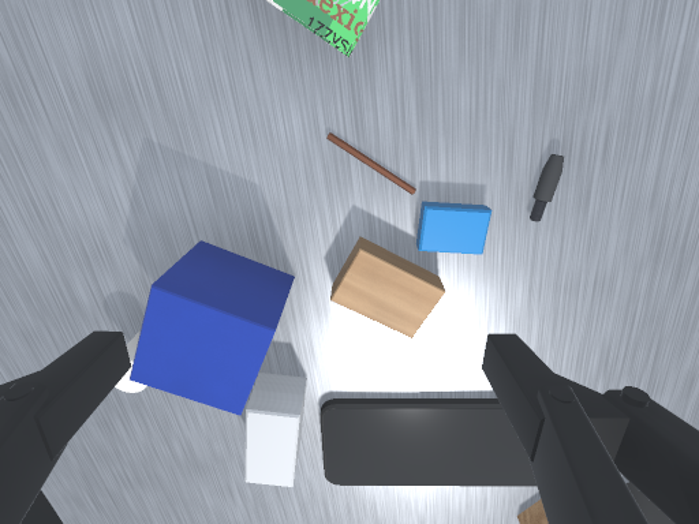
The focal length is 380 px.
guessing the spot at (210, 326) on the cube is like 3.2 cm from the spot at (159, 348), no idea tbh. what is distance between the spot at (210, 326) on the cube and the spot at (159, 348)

2.7 cm

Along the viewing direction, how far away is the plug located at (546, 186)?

17.8 cm, roughly.

